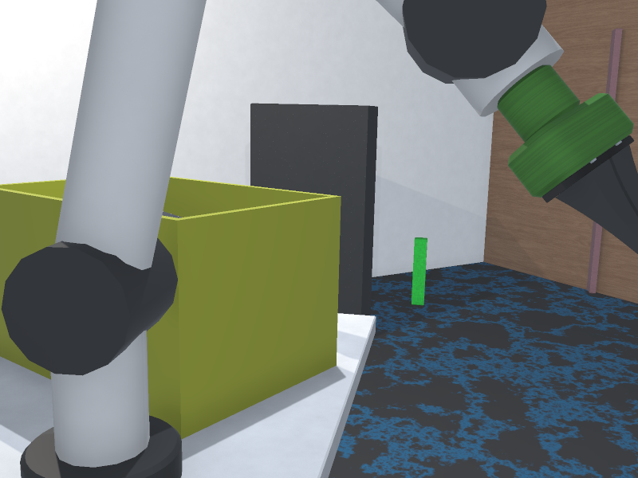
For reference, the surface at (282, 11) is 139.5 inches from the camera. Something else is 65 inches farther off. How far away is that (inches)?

204.5

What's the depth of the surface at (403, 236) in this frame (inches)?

167

